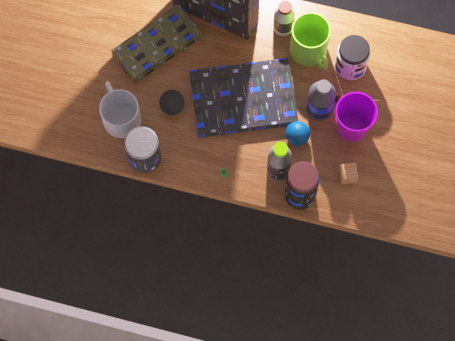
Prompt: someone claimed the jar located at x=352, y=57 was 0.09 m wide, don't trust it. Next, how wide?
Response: 0.07 m

